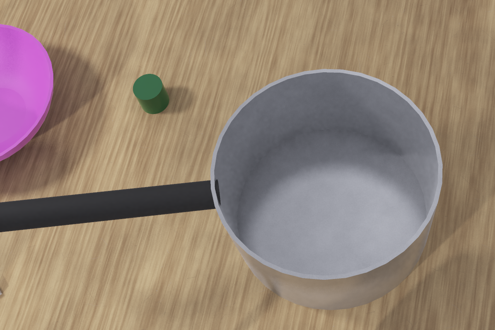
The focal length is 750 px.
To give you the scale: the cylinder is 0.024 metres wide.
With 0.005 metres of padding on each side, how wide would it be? 0.034 metres
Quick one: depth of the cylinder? 0.602 metres
